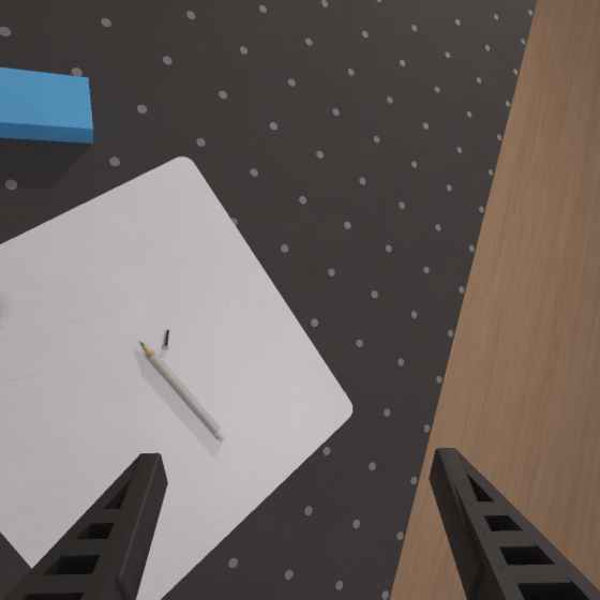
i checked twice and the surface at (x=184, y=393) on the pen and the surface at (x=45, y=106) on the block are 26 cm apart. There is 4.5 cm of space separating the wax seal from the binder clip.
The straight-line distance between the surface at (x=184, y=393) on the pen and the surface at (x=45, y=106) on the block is 26 cm.
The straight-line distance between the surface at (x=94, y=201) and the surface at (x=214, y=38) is 21.4 cm.
